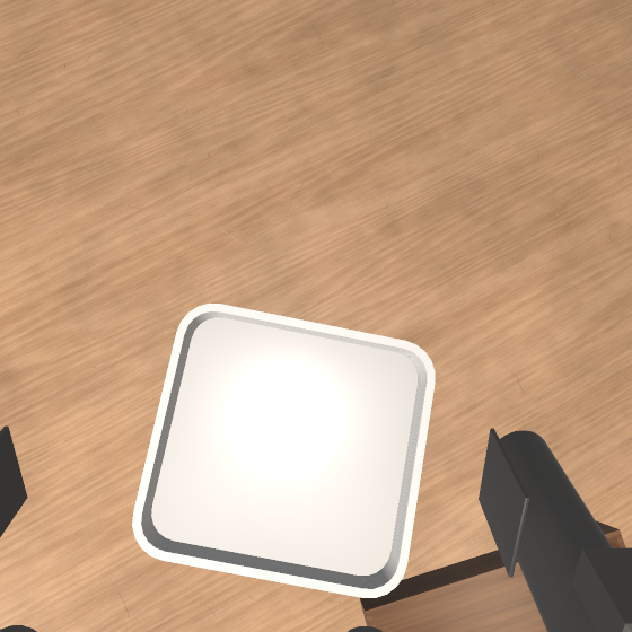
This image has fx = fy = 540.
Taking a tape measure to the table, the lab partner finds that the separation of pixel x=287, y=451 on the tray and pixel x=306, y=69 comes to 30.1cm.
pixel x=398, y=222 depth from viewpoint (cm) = 41.7
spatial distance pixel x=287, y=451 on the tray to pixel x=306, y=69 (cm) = 30.1
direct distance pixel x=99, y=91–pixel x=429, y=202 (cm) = 27.3
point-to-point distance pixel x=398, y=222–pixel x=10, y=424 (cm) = 31.9
